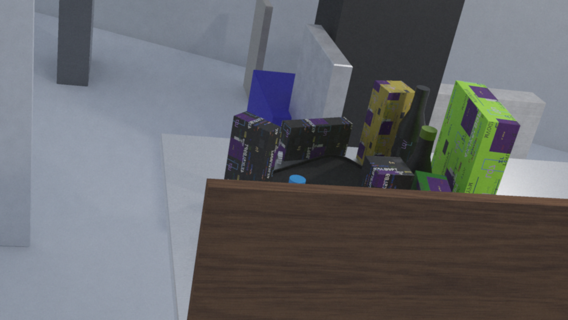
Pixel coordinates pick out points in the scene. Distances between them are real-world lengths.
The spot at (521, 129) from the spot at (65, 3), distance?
8 feet

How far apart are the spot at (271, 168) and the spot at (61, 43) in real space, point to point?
9 feet

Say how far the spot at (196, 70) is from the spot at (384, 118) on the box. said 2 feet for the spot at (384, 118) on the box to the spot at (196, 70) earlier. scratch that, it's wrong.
10 feet

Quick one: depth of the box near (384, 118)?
5 feet

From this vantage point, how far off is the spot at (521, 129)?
12 feet

